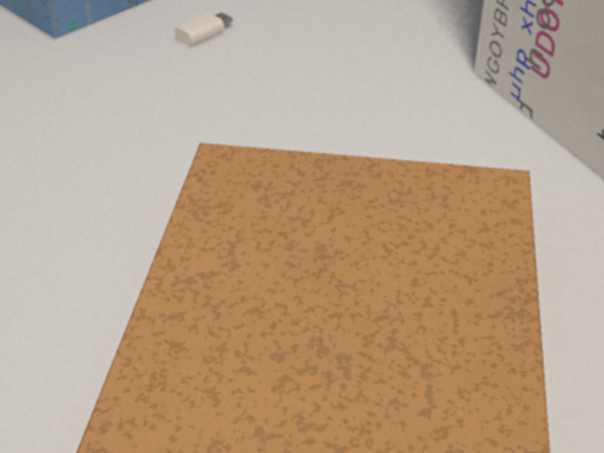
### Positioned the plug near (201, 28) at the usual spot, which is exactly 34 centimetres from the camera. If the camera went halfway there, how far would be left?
17 centimetres

